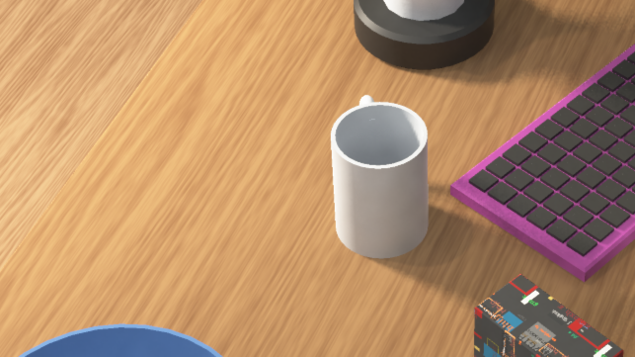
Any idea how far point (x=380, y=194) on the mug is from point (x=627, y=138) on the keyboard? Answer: approximately 0.2m
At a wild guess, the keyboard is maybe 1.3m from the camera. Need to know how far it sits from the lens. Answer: approximately 1.4m
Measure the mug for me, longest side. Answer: approximately 0.1m
